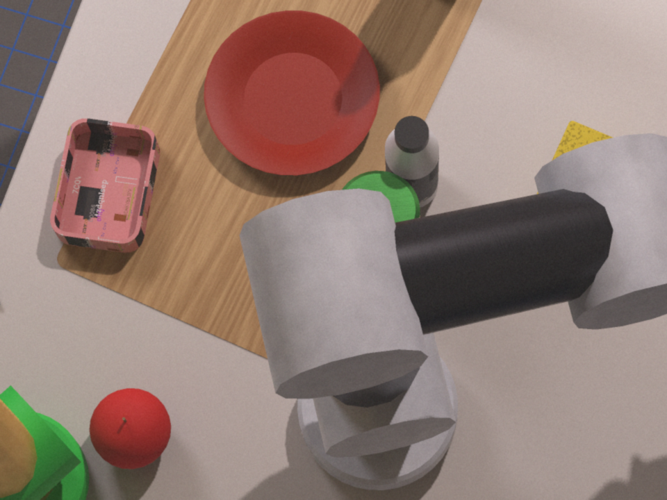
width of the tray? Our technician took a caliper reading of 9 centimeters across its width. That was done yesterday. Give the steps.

Physical span = 9.0 cm (as stated)
There's nothing to calculate: the width is 9.0 cm.
